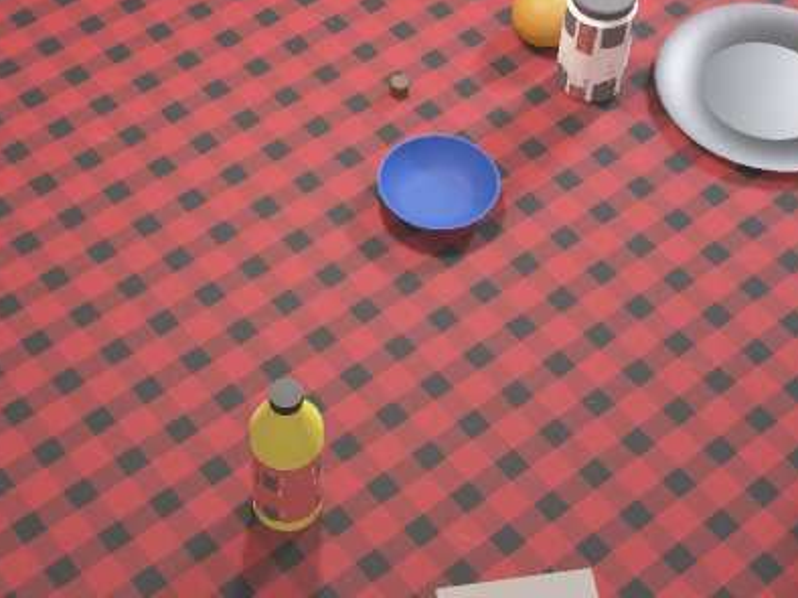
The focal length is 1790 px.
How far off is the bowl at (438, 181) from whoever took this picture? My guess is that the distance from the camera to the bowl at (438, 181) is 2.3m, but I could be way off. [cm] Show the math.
Real size ≈ 12.9 cm
Edges: (377, 182), (499, 182)
Size in the image = 499 - 377 = 122 px
Depth = focal length × real size / size in the image = 1790 × 12.9 / 122 = 189.3 cm
